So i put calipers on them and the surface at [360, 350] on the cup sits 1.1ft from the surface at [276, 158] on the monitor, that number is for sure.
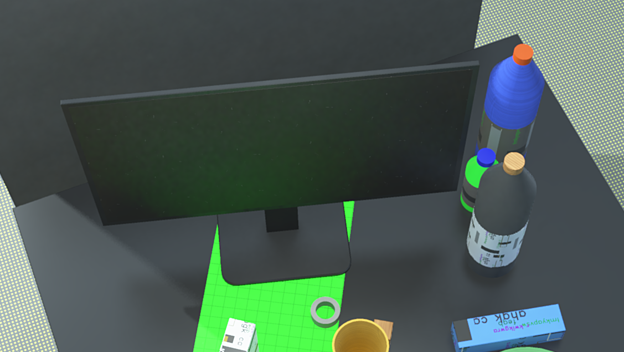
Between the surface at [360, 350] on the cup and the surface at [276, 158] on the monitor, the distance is 1.1ft.
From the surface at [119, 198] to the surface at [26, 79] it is 1ft.
